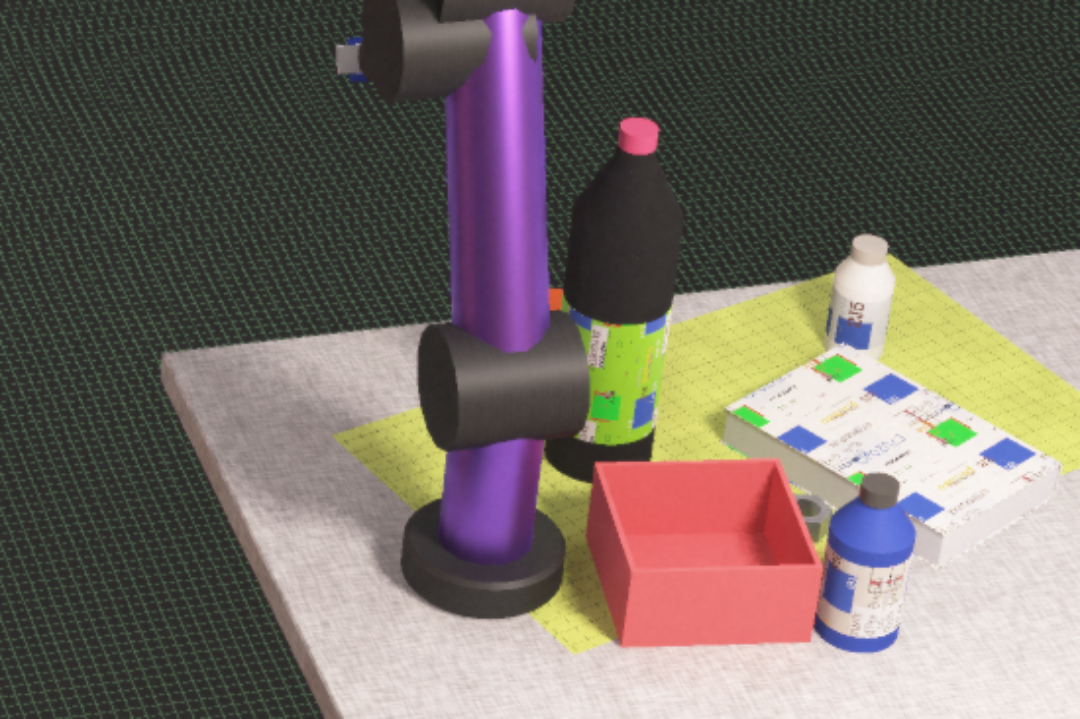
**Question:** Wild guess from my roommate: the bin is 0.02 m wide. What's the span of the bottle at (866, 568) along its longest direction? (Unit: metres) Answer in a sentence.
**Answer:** It's 0.15 m long.

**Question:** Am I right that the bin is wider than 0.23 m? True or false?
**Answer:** False

